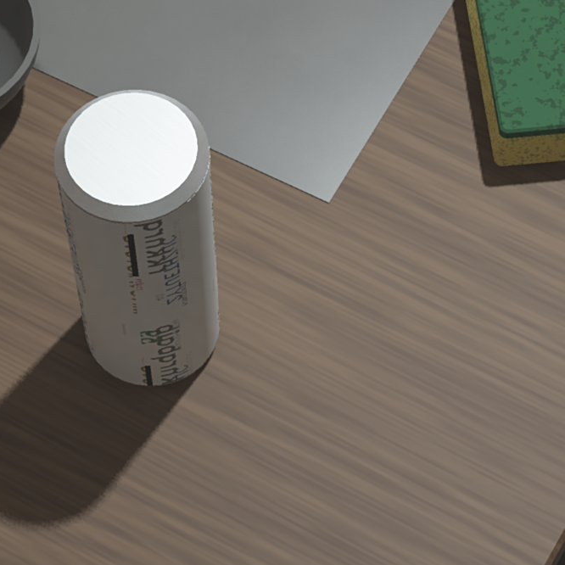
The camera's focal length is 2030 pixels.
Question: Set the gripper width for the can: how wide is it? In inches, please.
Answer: It measures about 2 inches.

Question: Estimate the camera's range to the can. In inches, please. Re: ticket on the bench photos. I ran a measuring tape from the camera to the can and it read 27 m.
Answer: That 27 m doesn't fit this picture. I'd estimate 27 inches.

